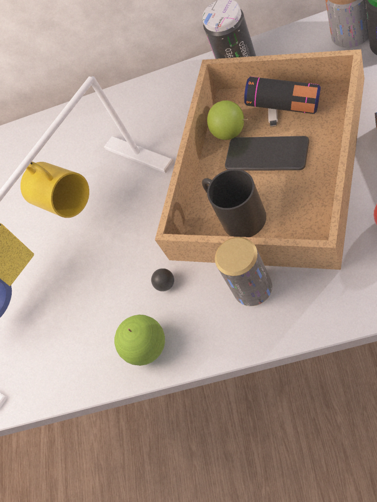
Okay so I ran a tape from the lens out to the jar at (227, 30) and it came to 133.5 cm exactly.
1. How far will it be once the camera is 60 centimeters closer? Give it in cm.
73.5 centimeters
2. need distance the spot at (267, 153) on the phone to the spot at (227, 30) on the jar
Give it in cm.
Roughly 26.7 centimeters
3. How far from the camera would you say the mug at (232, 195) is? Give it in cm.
Roughly 127.7 centimeters
